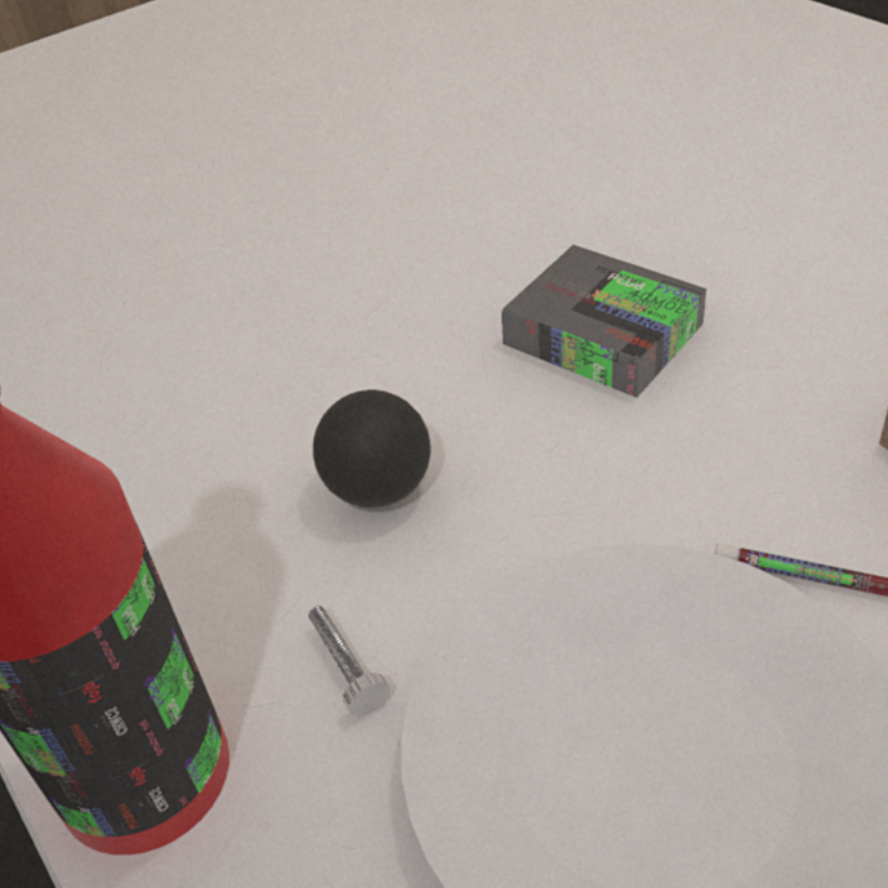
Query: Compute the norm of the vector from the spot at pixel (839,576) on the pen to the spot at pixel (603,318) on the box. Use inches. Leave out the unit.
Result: 7.4
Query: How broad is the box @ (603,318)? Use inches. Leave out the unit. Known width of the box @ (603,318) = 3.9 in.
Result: 3.9
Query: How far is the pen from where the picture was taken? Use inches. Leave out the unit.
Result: 19.8
